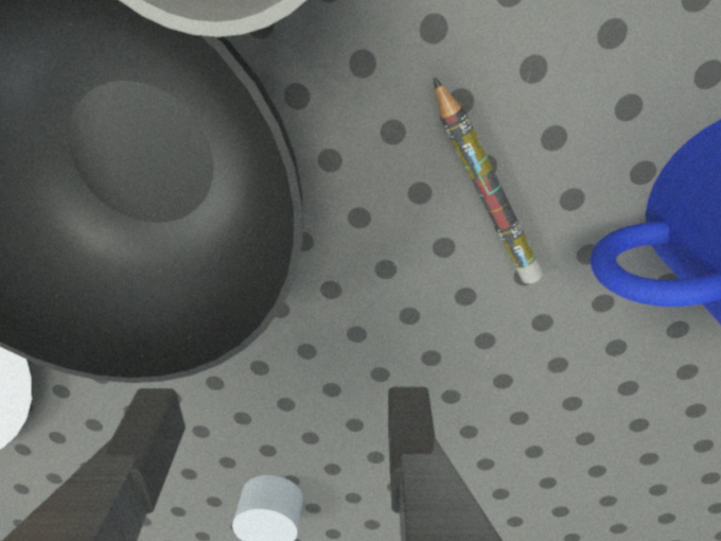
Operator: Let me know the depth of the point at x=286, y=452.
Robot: 34.2 cm
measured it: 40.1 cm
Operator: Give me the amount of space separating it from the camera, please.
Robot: 40.1 cm
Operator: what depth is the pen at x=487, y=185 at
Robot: 27.1 cm
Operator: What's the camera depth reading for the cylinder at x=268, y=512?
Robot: 39.1 cm
